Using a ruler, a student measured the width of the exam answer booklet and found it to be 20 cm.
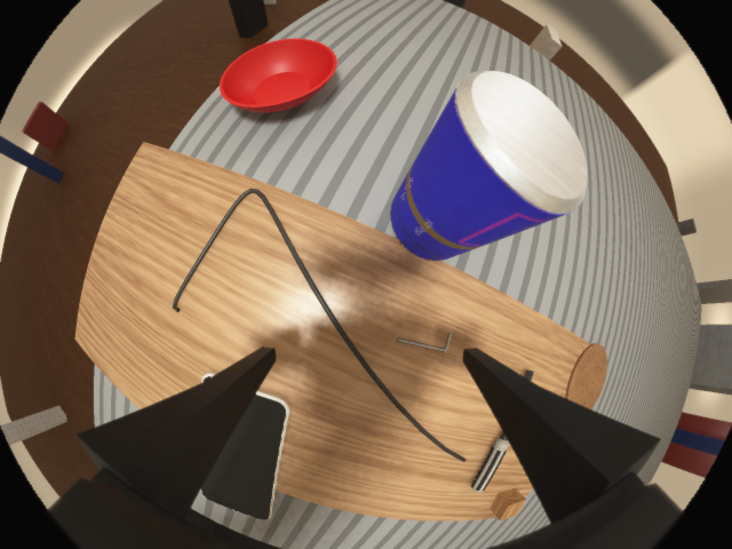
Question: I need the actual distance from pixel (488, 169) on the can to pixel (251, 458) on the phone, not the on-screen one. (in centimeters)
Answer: 23.4

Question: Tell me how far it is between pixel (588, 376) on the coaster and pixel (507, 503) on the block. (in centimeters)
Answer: 17

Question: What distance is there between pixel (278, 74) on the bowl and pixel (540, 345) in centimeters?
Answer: 36.9

